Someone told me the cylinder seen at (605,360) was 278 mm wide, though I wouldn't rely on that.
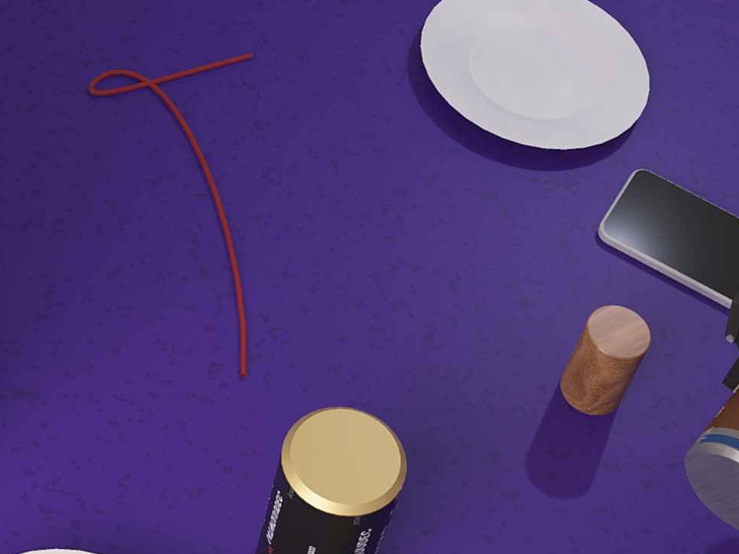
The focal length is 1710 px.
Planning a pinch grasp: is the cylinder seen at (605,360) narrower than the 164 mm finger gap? Yes
